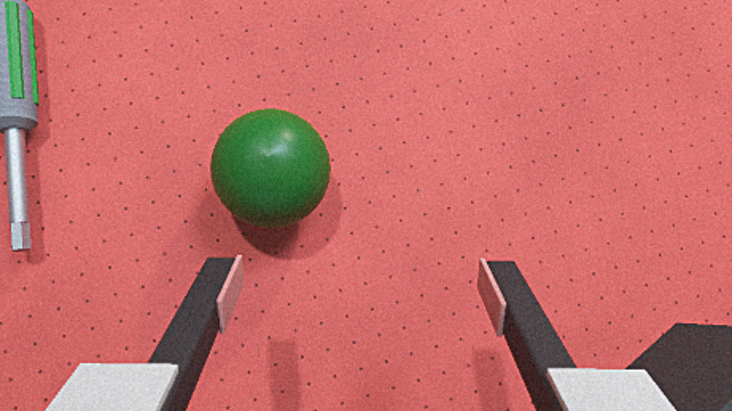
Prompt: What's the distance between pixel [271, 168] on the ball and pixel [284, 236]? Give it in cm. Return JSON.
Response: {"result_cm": 4.6}

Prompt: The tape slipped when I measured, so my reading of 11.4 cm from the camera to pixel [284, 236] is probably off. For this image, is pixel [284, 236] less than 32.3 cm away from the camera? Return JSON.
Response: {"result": true}

